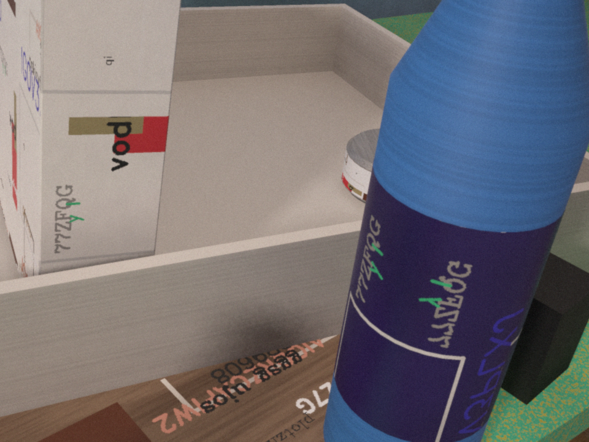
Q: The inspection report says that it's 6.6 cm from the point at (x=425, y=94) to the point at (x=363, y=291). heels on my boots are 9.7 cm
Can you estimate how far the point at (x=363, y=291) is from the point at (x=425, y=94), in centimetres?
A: 6.6 centimetres
